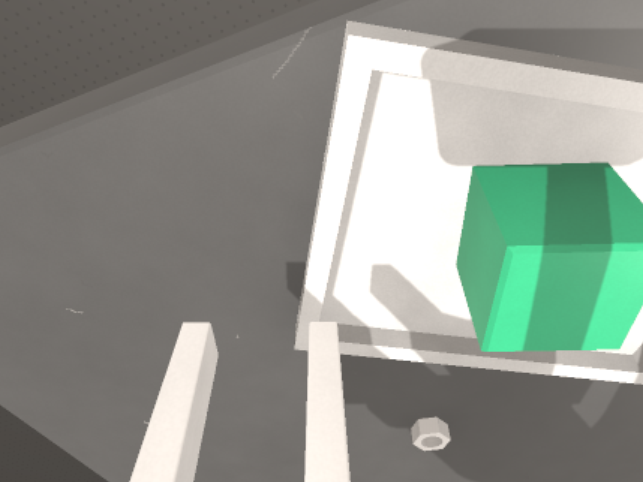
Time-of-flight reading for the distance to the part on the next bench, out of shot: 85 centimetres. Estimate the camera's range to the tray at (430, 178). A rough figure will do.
15 centimetres
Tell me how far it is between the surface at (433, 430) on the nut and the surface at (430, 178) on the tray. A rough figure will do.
14 centimetres
